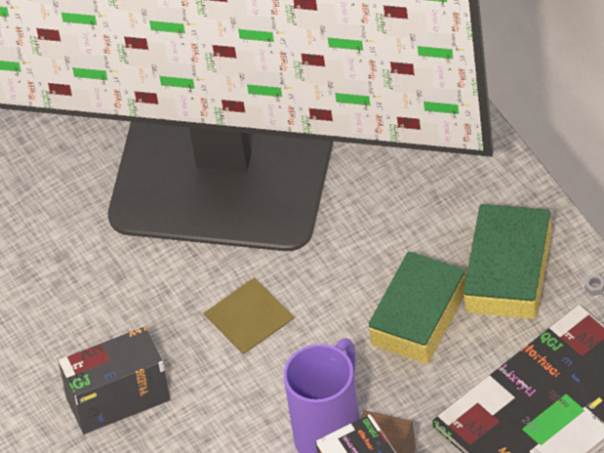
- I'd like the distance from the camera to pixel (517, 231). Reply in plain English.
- 5.19 m.
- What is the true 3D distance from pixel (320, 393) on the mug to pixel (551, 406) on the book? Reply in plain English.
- It comes to 0.24 m.
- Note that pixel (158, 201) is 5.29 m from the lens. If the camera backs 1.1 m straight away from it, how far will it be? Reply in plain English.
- That would be 6.39 m.
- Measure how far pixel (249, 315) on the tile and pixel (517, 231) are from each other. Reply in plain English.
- 0.29 m
